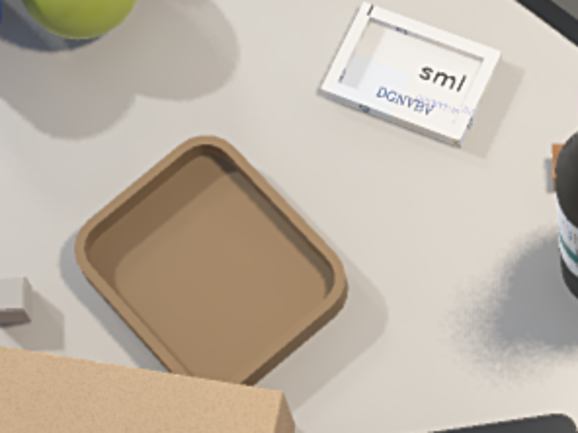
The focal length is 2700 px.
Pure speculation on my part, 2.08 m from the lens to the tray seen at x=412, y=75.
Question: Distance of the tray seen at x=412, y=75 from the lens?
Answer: Approx. 1.63 m

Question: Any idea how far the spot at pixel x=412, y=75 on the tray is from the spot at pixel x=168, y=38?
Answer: Approx. 0.15 m

